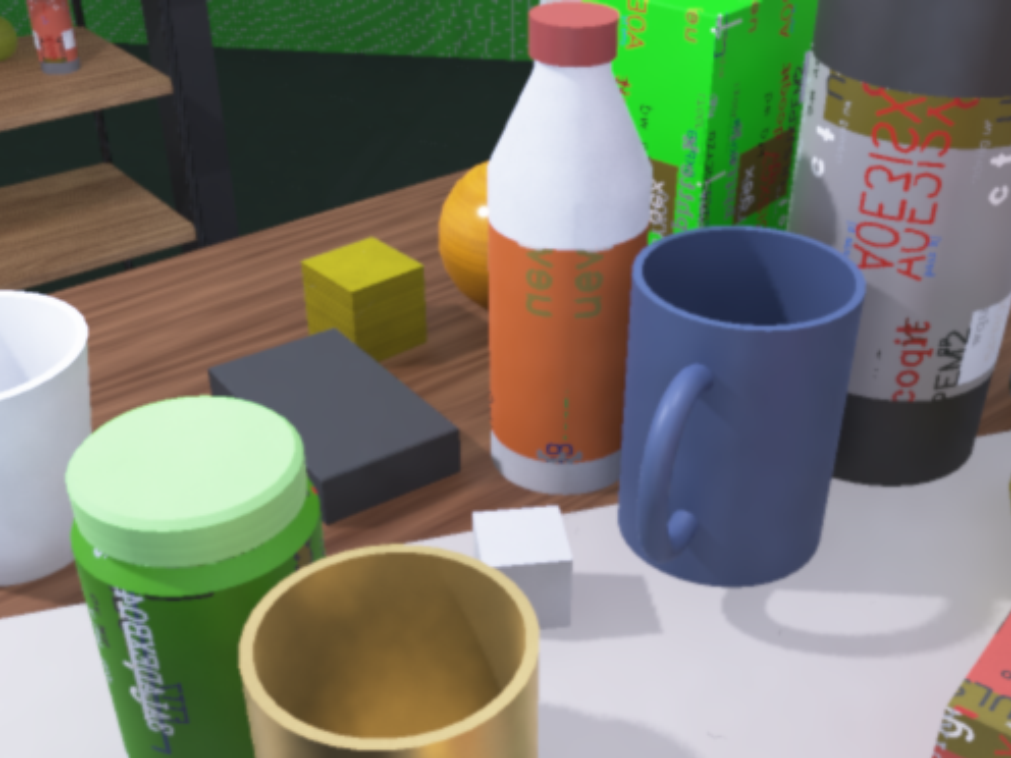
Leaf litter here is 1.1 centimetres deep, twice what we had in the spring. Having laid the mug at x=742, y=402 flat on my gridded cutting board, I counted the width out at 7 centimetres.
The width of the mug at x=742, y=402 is 7 centimetres.
